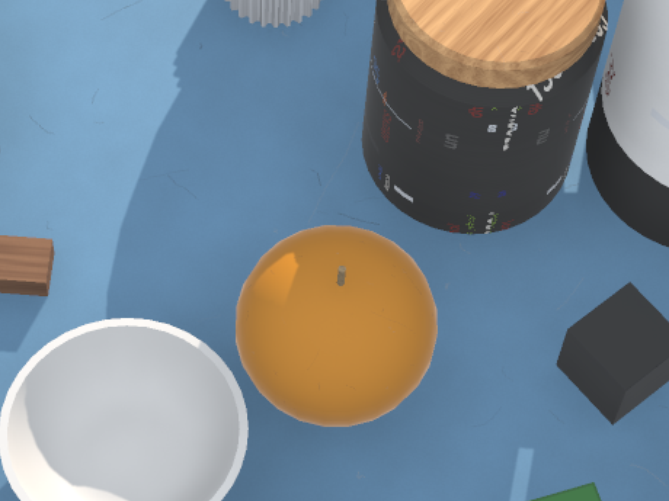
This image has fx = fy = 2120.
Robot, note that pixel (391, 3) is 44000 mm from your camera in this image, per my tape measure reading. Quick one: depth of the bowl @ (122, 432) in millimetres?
749 mm
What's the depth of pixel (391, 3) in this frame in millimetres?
About 712 mm, going by the photo. Is 44000 mm a typo?
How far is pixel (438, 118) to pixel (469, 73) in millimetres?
29 mm
